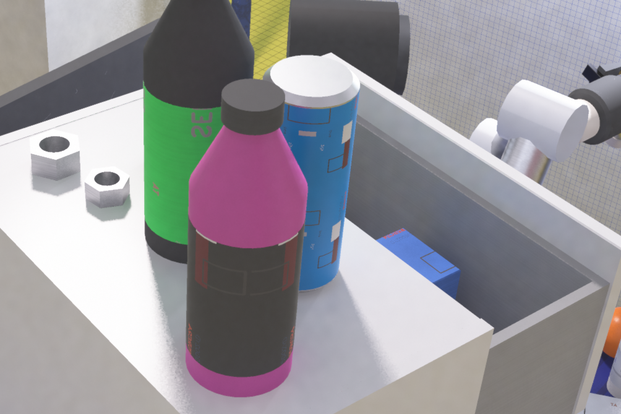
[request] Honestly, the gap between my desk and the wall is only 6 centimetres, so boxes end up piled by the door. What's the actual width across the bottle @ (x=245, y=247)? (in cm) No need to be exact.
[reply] 6
